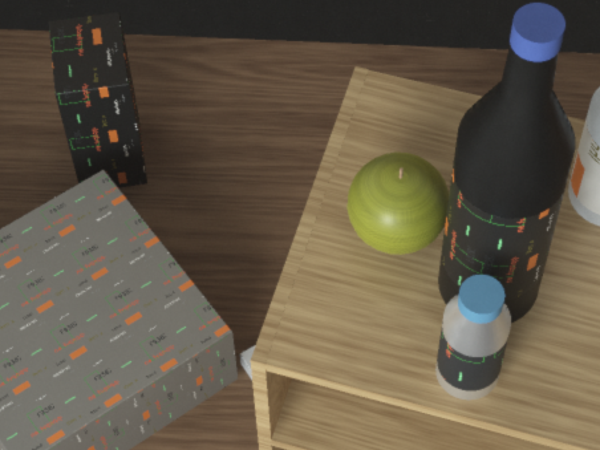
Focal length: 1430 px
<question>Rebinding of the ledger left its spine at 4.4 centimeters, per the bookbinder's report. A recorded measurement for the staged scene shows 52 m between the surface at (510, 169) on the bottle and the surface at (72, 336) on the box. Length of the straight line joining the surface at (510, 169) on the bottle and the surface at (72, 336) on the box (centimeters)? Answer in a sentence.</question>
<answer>That 52 m doesn't fit this picture. I'd estimate 52.2 centimeters.</answer>
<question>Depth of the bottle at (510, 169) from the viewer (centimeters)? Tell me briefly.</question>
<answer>Close to 89.2 centimeters.</answer>
